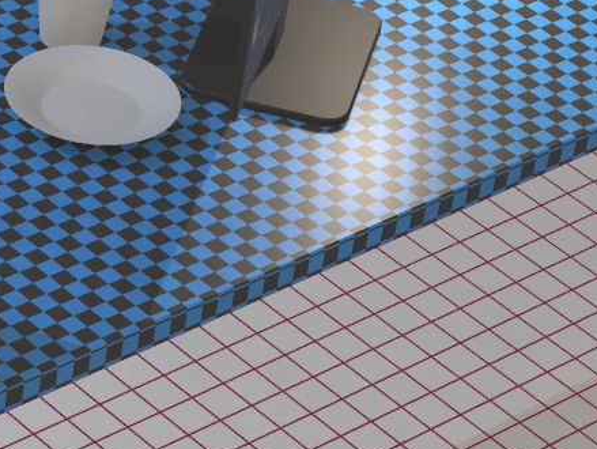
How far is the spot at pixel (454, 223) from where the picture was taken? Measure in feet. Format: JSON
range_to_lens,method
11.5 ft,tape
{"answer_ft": 11.5}
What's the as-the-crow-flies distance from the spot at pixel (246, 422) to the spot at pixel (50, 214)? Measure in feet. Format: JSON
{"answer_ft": 2.1}
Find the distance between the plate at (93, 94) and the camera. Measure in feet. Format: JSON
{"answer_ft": 9}
